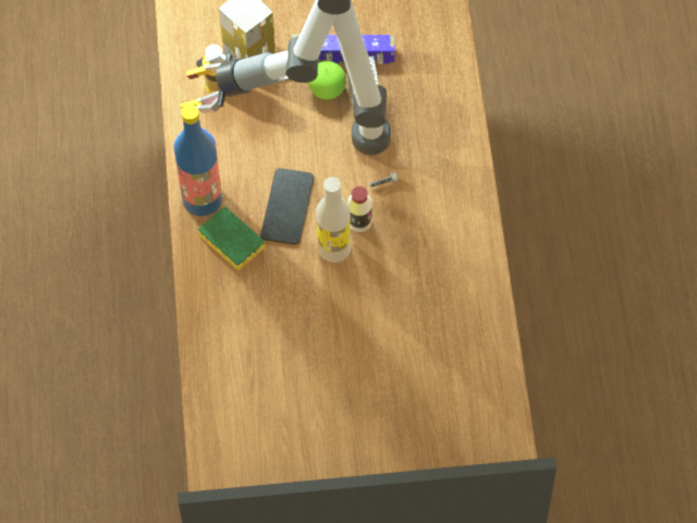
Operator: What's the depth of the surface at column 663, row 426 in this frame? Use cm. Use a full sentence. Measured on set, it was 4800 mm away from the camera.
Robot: The z-distance from the camera to the surface at column 663, row 426 is 480 cm.
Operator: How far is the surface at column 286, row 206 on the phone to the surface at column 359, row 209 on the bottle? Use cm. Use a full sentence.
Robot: Measured point to point, the surface at column 286, row 206 on the phone and the surface at column 359, row 209 on the bottle are 16 cm apart.
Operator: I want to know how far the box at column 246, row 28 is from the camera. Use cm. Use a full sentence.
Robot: In camera coordinates, the box at column 246, row 28 has a depth of 408 cm.
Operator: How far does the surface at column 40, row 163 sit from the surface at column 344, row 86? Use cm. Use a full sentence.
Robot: In the real scene, the surface at column 344, row 86 and the surface at column 40, row 163 are separated by 118 cm, point to point.
